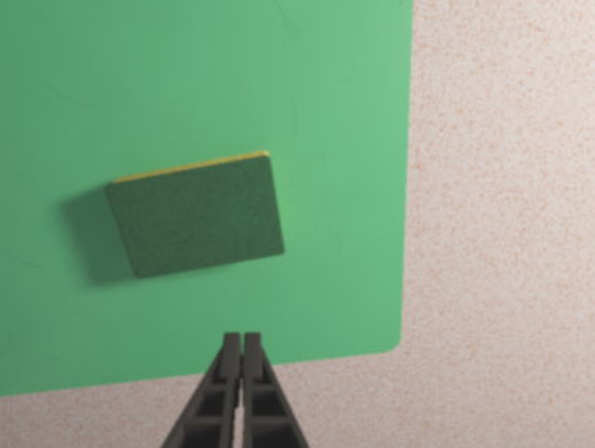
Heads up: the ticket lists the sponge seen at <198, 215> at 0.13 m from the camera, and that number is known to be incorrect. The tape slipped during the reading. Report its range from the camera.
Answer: 0.189 m
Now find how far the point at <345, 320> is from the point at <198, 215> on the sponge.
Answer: 0.148 m
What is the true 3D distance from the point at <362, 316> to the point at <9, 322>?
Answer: 0.278 m
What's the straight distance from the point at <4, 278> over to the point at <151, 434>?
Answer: 0.189 m
